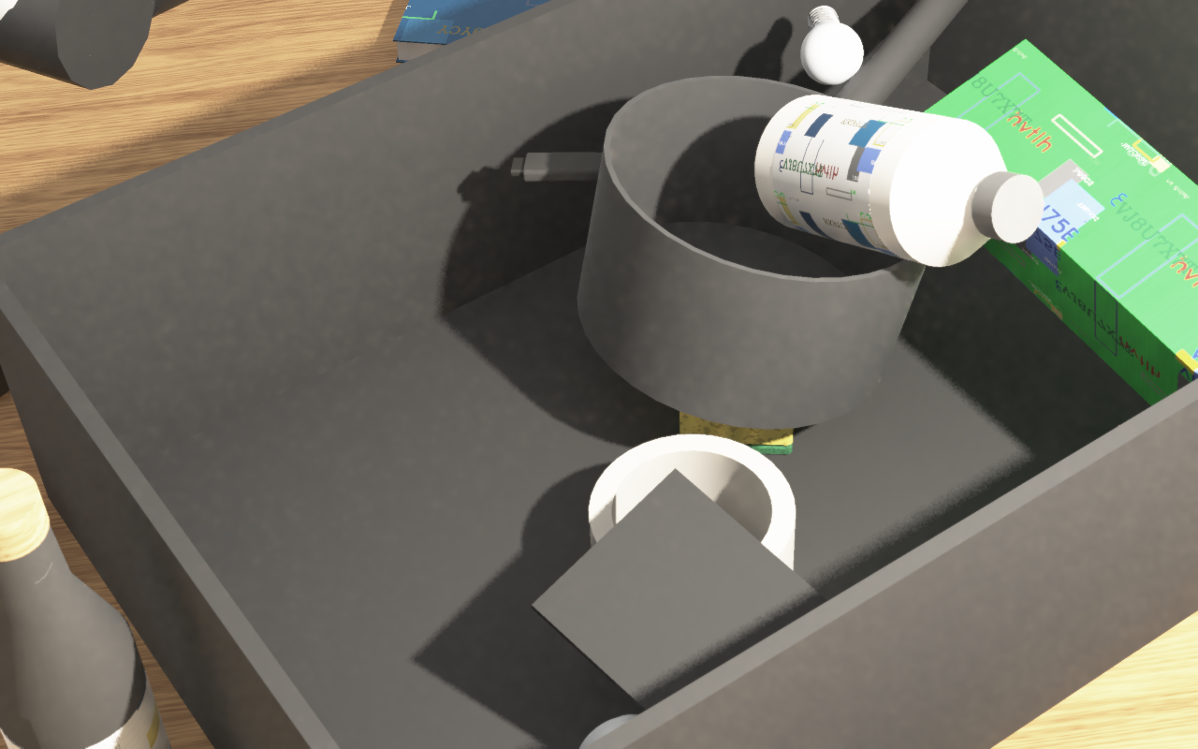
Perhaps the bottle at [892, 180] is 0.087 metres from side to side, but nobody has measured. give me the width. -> 0.066 metres
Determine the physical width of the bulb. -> 0.032 metres
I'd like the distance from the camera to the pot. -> 0.916 metres
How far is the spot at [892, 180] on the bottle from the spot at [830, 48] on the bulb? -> 0.181 metres
